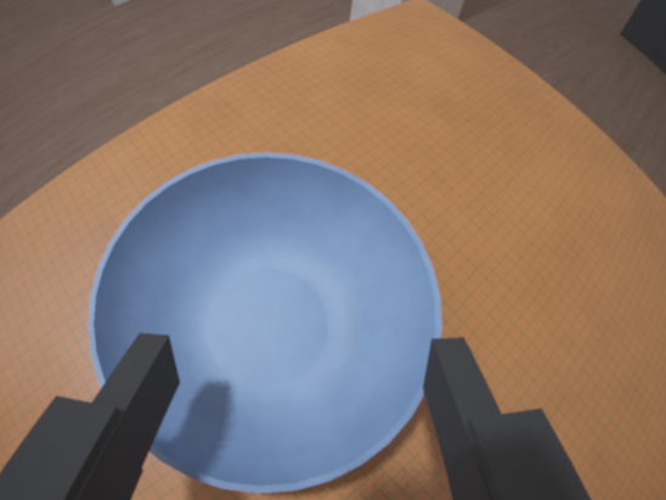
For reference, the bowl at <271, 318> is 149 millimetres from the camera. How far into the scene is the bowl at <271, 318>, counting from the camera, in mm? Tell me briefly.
That's given as 149 millimetres.
